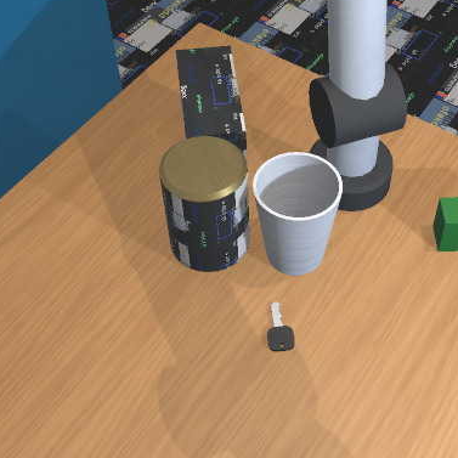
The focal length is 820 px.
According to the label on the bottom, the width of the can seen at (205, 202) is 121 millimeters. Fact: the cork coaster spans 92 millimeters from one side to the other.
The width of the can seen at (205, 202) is 121 millimeters.
